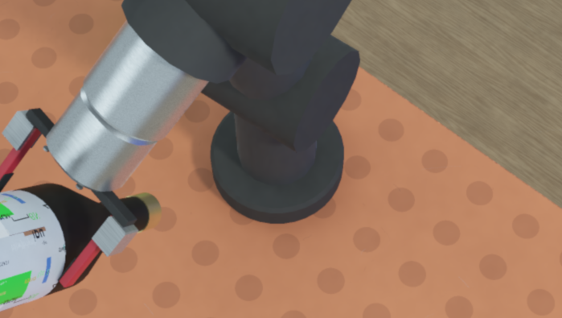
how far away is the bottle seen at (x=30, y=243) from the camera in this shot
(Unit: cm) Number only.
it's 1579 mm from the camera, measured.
157.9
